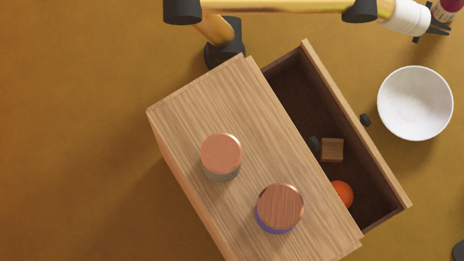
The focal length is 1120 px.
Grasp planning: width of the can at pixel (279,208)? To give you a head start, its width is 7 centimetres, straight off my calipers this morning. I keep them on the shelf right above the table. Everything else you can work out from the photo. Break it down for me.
Physical span = 7.0 cm, as given
Answer: 7.0 cm
